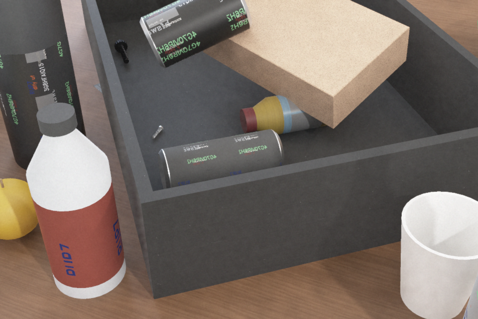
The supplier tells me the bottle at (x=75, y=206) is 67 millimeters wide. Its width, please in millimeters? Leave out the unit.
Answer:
67
